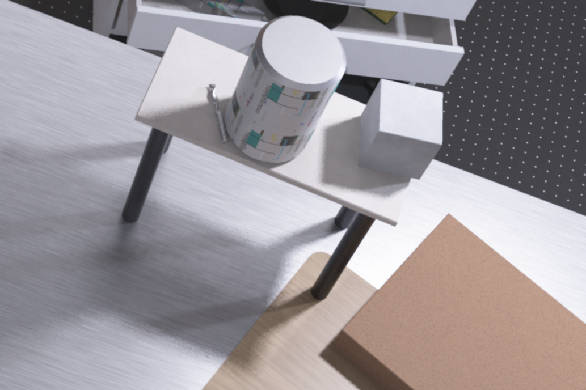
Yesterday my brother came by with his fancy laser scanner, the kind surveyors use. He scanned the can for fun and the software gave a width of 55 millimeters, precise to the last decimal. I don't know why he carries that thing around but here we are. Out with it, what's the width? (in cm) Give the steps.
True size ~ 5.5 cm (given)
No estimate is needed, so the answer is 5.5 cm.
